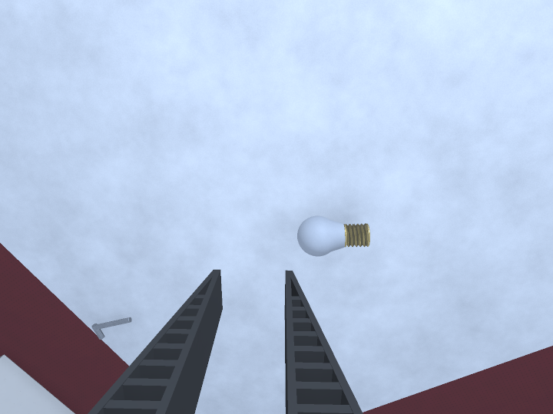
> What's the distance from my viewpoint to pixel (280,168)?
The camera is 35.6 cm from pixel (280,168).
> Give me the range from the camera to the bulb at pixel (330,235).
Maybe 34.1 cm.
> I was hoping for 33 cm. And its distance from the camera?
It's 34.1 cm away.
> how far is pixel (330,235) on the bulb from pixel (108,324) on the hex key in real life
Approximately 33.5 cm.
